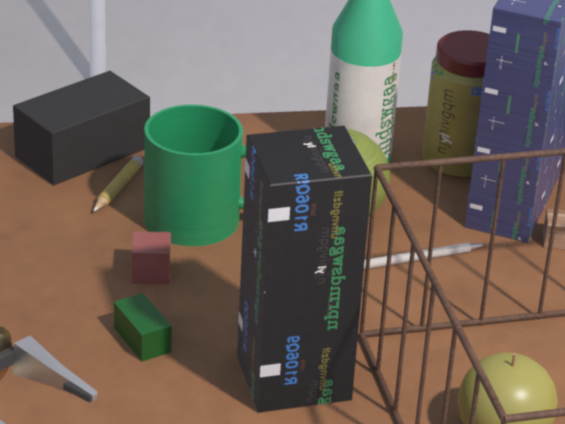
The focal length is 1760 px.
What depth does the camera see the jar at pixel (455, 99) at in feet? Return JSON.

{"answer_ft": 4.9}

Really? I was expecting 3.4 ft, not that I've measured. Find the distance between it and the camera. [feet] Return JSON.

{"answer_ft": 4.9}

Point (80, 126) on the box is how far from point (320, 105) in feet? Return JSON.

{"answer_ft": 5.5}

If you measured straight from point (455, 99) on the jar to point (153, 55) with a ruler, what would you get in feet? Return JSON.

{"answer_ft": 5.9}

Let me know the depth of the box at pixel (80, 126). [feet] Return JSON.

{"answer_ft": 4.9}

